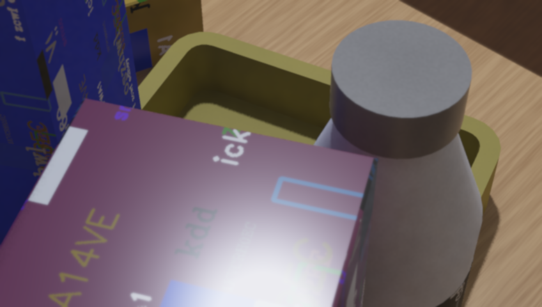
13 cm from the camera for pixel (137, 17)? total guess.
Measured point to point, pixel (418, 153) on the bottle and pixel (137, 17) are 22.3 cm apart.
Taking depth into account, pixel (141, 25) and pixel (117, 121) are 22.2 cm apart.
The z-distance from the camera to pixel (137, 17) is 41.1 cm.
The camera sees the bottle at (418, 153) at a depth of 21.3 cm.
